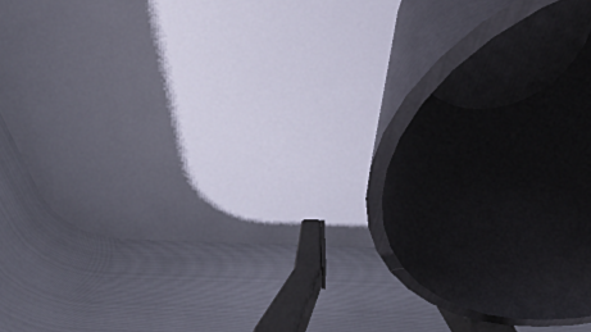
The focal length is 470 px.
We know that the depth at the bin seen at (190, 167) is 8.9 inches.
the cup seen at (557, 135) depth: 6.6 inches
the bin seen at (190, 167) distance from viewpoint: 8.9 inches
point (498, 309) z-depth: 5.2 inches
